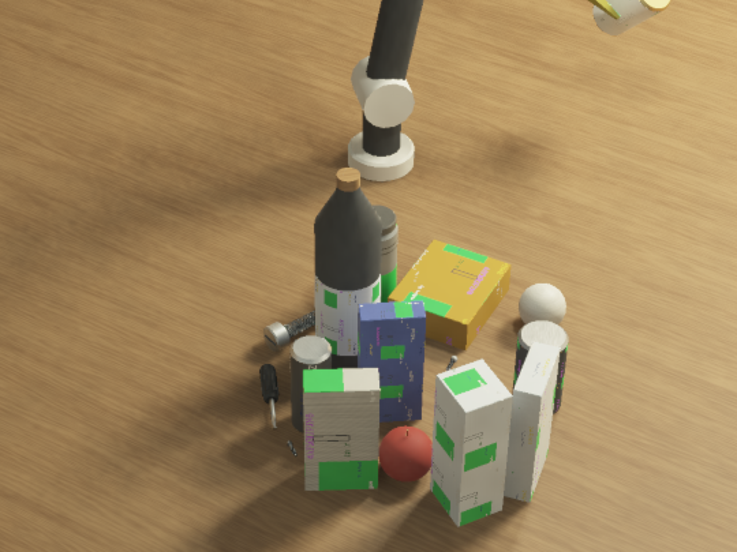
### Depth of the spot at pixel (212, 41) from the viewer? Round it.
2.9m

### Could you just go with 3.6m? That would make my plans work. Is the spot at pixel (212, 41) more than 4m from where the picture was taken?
no

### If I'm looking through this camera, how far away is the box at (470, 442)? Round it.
2m

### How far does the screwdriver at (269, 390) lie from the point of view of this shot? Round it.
2.2m

